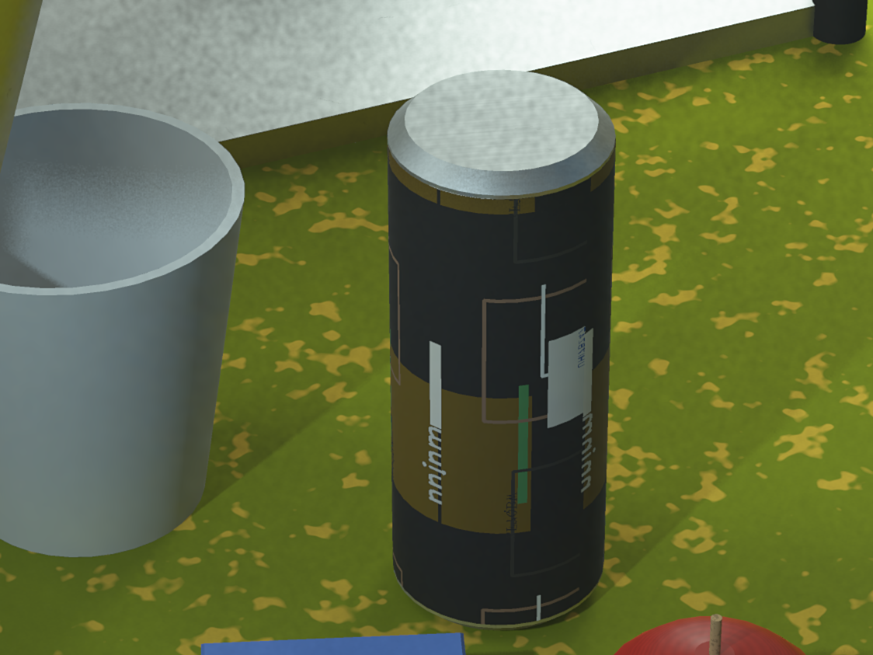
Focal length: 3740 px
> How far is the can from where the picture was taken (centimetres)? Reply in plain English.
The depth of the can is 87.1 cm.
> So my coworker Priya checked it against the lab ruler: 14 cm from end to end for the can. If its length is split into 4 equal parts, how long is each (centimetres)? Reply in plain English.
That would be 3.5 cm.
